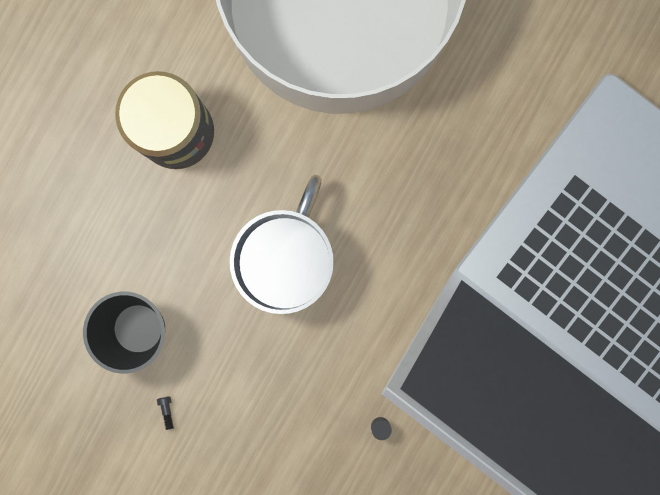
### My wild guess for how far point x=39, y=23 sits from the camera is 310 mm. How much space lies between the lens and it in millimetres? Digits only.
1080

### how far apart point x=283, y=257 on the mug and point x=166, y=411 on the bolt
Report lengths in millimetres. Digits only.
166

